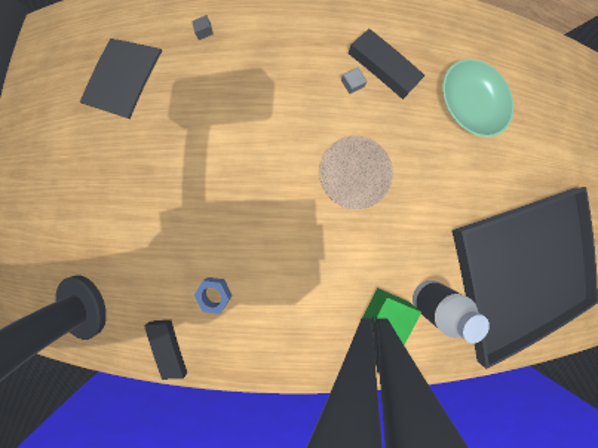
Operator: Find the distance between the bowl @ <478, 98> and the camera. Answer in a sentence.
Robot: The depth is 365 millimetres.
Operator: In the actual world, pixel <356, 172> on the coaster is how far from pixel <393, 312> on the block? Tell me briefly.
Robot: Looks like 169 millimetres.
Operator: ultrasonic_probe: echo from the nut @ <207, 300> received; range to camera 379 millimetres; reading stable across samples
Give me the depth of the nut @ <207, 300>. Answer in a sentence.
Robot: I'll go with the given 379 millimetres.
